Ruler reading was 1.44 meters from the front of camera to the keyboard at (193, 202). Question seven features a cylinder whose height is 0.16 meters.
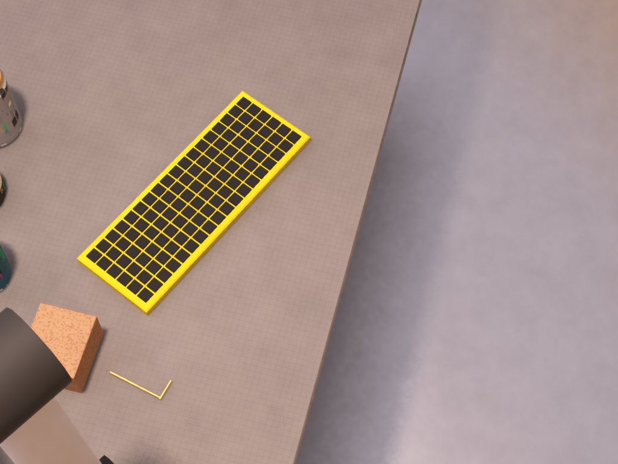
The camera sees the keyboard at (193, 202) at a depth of 1.44 meters.
